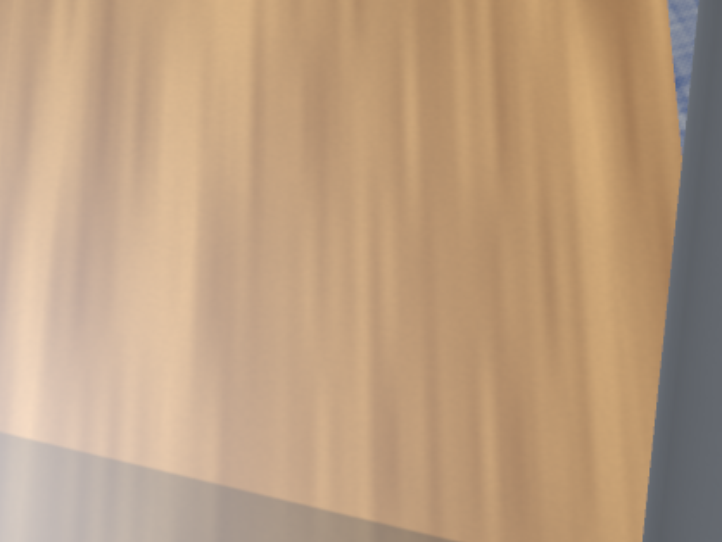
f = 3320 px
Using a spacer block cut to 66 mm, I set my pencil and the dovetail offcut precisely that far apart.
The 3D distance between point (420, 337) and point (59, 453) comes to 40 mm.
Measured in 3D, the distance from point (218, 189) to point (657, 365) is 53 mm.
